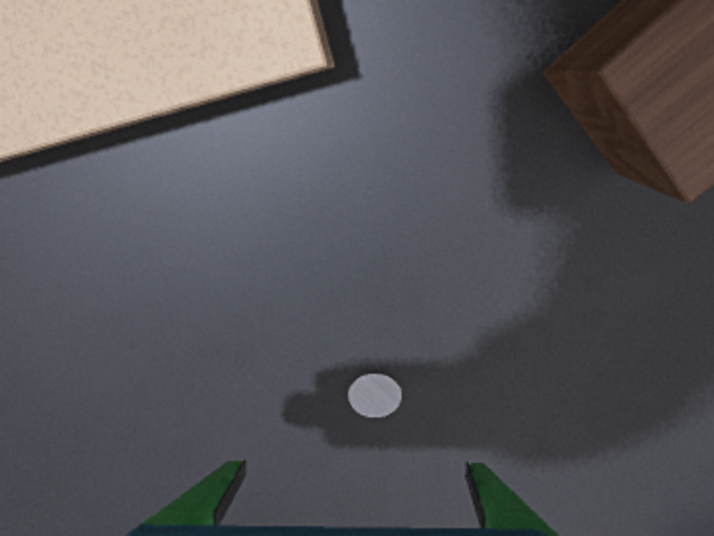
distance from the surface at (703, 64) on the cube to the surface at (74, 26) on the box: 14.9 centimetres
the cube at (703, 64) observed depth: 10.5 centimetres
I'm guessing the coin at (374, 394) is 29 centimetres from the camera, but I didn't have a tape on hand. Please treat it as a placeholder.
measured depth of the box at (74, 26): 12.6 centimetres
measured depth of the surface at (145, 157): 16.1 centimetres
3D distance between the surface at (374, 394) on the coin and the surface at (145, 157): 11.7 centimetres
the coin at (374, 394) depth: 18.8 centimetres
